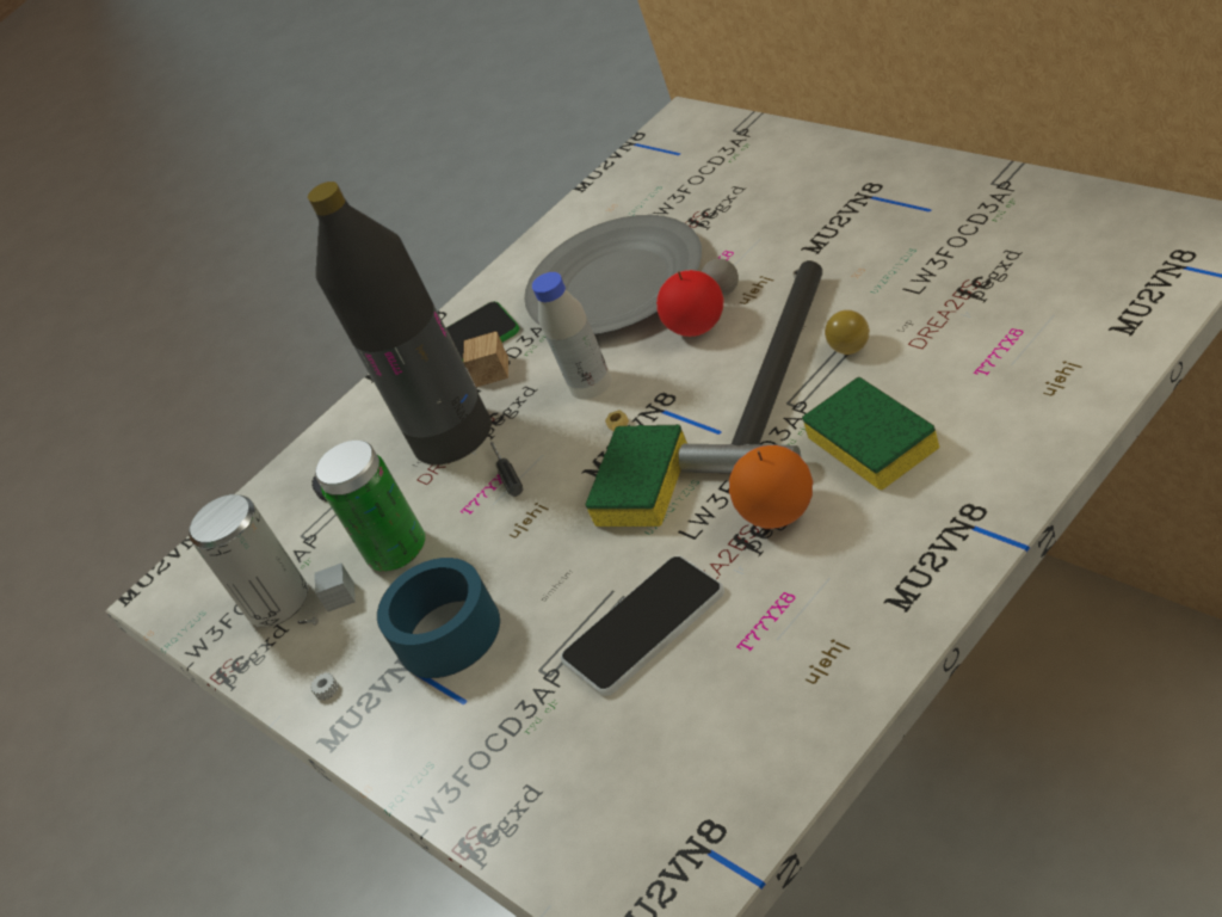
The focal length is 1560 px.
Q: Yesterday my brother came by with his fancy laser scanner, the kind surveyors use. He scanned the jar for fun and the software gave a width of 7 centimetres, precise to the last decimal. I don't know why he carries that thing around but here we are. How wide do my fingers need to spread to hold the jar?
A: 7 centimetres.
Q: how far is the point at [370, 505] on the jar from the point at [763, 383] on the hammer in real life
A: 44 centimetres.
